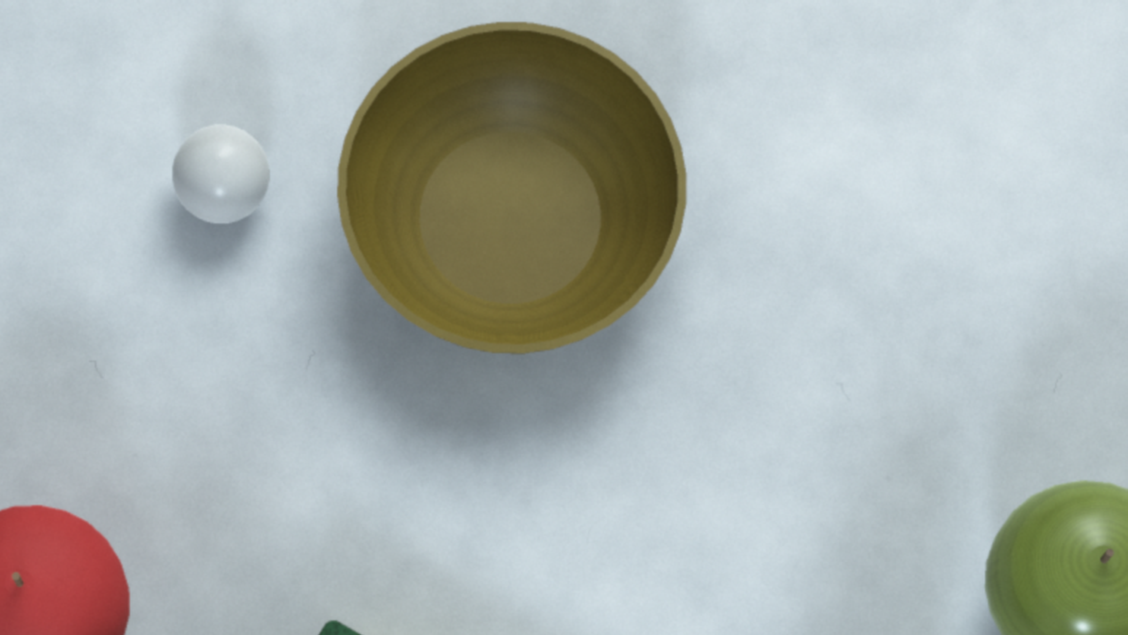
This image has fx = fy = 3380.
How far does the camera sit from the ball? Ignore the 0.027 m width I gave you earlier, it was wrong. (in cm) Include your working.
True size ≈ 3.3 cm
Opposite edges: (172, 174), (269, 174)
Size in pixels = 269 - 172 = 97 px
Distance = focal length × true size / size in pixels = 3380 × 3.3 / 97 = 115.0 cm
